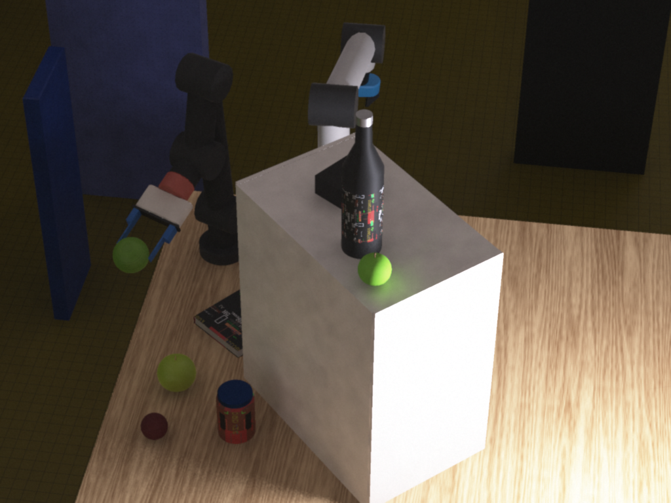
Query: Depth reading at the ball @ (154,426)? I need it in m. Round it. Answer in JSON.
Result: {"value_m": 3.3}
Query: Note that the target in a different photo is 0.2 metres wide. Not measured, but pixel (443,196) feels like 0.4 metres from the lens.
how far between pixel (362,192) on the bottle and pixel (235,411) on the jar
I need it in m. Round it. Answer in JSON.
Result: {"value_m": 0.6}
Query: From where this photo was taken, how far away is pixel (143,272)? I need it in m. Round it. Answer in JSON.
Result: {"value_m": 5.2}
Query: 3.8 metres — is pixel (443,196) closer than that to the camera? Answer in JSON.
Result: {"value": false}
